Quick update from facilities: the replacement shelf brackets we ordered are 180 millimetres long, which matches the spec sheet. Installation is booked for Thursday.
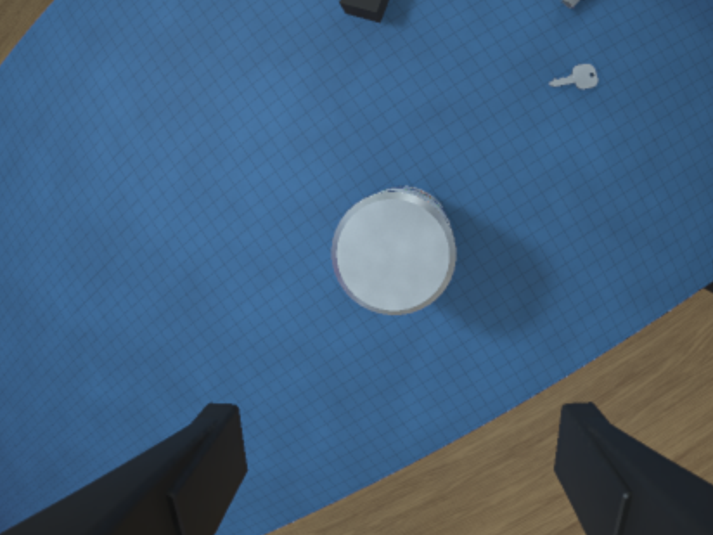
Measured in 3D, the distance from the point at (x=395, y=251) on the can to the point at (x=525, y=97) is 180 millimetres.
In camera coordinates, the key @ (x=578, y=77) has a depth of 351 millimetres.
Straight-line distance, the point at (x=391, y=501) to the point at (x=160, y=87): 1340 millimetres.
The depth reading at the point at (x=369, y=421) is 437 millimetres.
